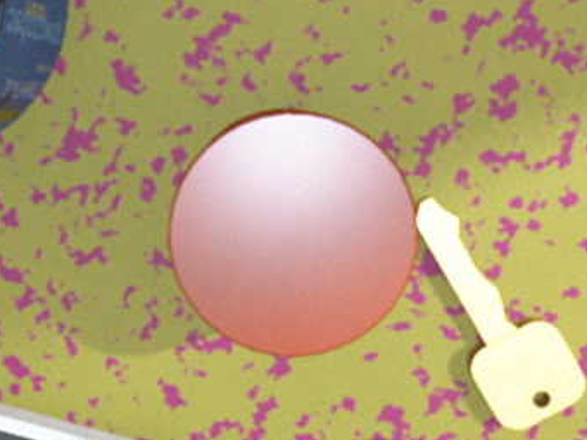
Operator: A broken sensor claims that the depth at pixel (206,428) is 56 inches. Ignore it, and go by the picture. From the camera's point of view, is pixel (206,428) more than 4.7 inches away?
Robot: yes
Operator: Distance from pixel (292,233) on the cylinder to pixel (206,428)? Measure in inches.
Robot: 2.3 inches
